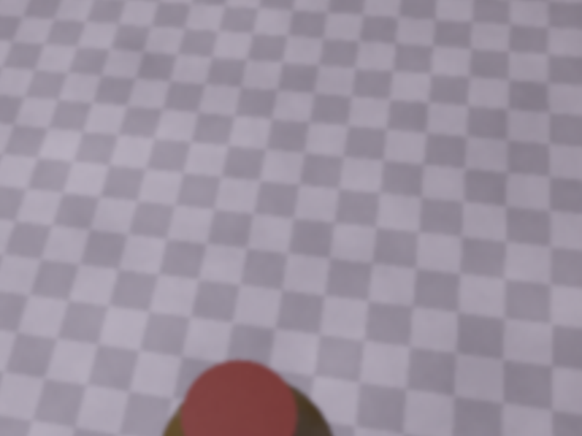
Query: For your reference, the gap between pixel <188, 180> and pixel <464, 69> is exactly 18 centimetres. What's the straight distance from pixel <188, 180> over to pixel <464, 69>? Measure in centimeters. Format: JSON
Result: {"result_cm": 18}
